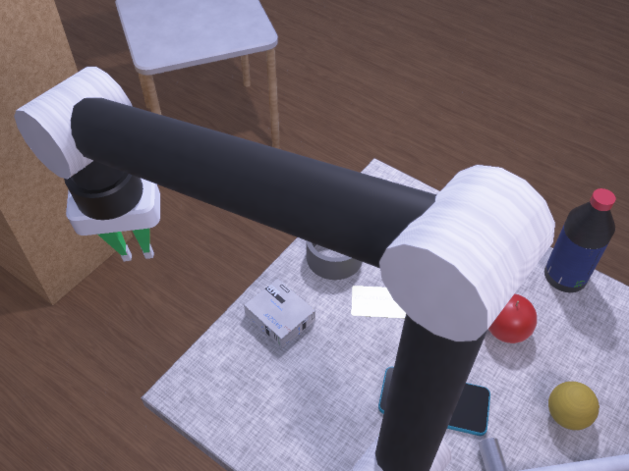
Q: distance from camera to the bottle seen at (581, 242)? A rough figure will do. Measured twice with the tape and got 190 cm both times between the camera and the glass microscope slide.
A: 97 cm
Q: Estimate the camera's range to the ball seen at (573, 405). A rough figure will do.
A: 88 cm
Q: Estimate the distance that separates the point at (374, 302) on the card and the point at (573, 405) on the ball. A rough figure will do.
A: 31 cm
